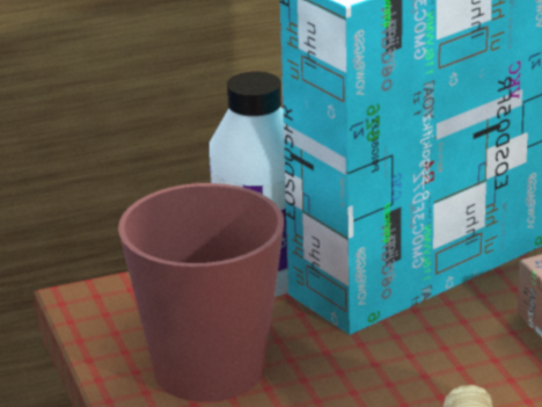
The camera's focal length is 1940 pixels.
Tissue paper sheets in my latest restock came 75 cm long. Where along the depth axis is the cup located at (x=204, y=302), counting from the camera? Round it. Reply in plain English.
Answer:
Somewhere near 98 cm.
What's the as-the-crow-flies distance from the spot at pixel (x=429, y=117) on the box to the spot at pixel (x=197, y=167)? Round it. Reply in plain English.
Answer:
~48 cm
